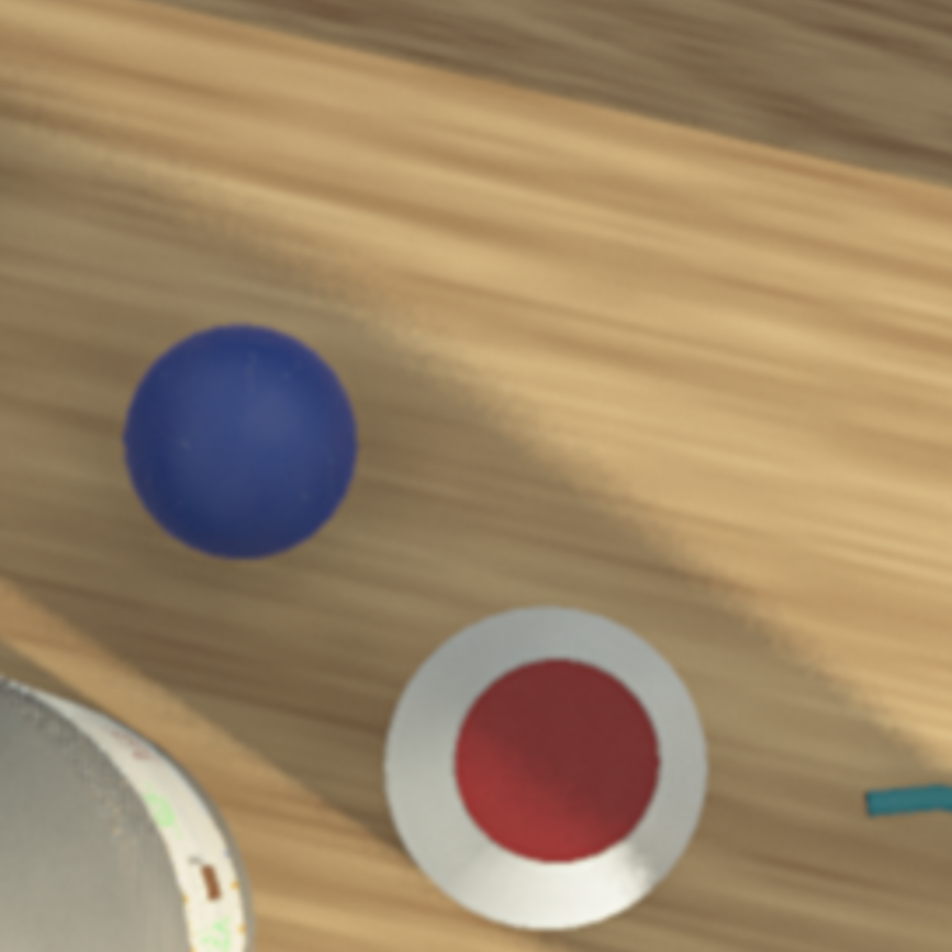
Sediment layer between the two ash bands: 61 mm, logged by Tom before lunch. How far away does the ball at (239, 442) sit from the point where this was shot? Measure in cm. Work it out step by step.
Real size ≈ 4.2 cm
Endpoints: (159, 358), (325, 524)
Apparent size = √((325 - 159)² + (524 - 358)²) = 235 px
Focal length ≈ 3040 px
Distance = focal length · real size / apparent size = 3040 · 4.2 / 235 = 54.3 cm
